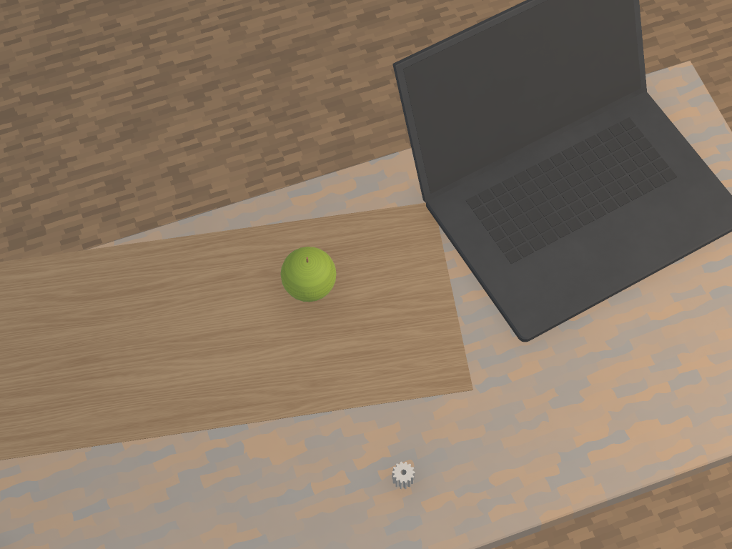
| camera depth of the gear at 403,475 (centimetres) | 173 |
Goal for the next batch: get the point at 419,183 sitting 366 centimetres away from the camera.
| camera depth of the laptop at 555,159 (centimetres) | 195 |
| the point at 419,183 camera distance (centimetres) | 195 |
